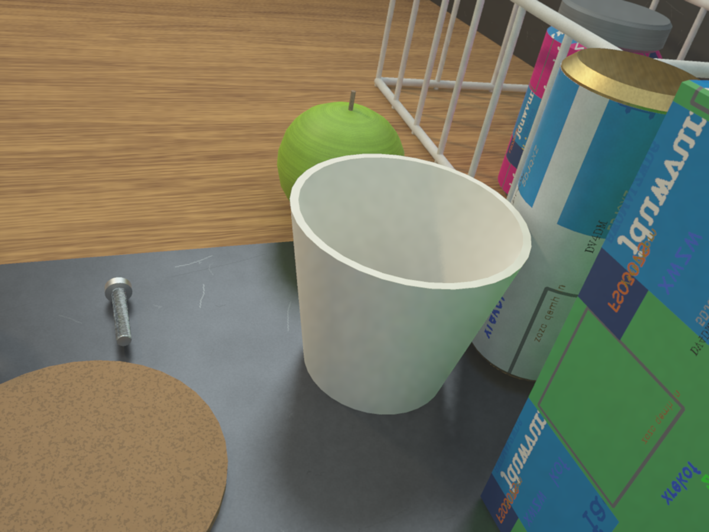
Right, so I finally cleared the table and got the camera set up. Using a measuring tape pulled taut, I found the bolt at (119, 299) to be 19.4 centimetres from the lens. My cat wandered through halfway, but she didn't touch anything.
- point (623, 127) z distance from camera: 14.9 centimetres
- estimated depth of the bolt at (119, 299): 19.4 centimetres
